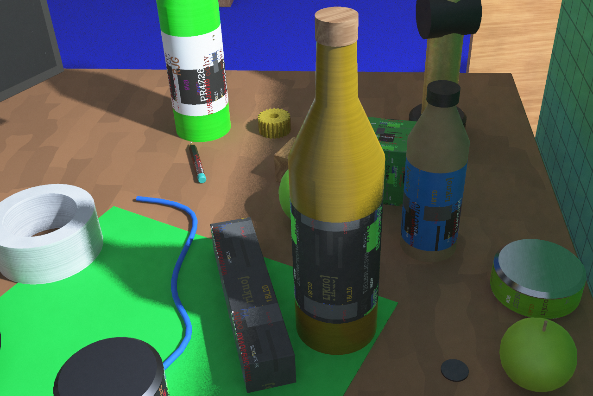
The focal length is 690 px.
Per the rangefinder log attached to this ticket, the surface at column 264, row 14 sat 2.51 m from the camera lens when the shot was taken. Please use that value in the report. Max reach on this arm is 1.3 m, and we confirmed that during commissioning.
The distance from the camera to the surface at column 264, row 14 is 2.51 m.
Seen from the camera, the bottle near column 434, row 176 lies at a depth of 0.52 m.
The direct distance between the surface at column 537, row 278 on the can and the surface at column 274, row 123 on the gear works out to 0.33 m.
